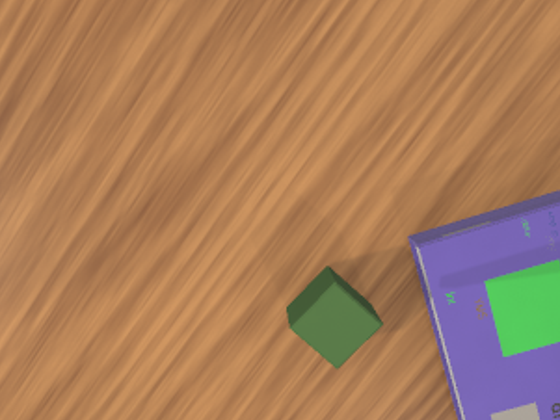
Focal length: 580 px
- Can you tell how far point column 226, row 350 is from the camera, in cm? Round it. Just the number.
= 28
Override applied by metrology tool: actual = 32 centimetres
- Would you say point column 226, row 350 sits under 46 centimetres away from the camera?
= yes
